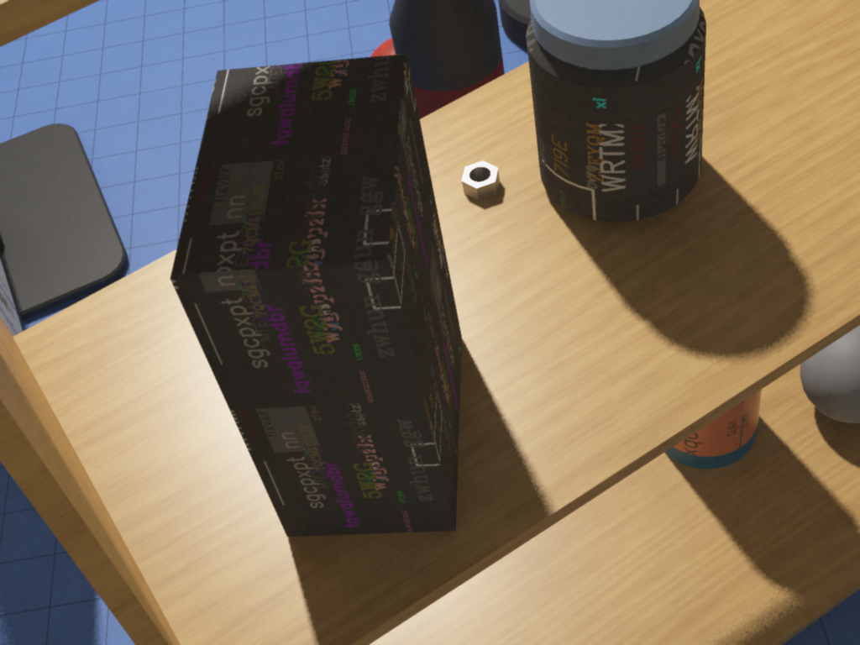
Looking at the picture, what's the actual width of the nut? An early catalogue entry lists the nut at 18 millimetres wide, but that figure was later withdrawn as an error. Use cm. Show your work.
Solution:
Distance: about 59.2 cm
Edge pixels: (462, 180), (499, 180)
Span in pixels = 499 - 462 = 37 px
Focal length: about 1250 px
Physical span = distance * span in pixels / focal length = 59.2 * 37 / 1250 = 1.8 cm
